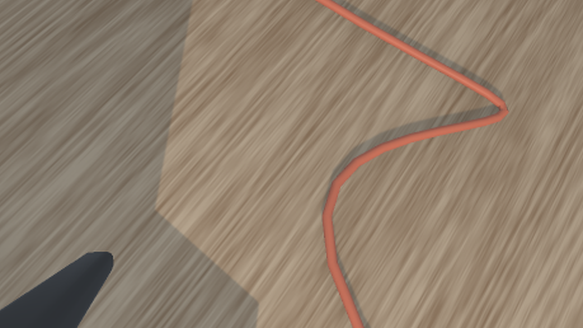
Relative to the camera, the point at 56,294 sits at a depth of 4.5 inches.
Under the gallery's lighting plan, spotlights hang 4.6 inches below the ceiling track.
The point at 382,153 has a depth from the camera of 12.1 inches.
